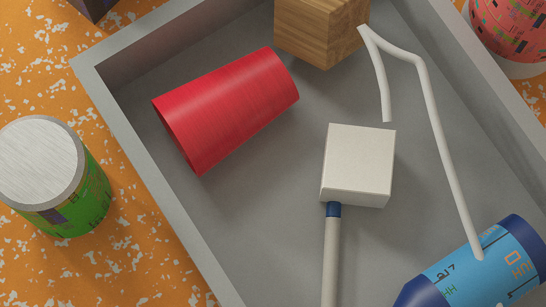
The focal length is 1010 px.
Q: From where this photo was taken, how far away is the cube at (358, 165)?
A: 73.4cm
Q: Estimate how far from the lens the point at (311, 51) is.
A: 75.7cm
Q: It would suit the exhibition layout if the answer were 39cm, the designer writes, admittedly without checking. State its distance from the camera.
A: 75.7cm
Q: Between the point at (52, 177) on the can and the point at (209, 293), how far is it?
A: 16.8cm
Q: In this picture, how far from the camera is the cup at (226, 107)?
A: 73cm
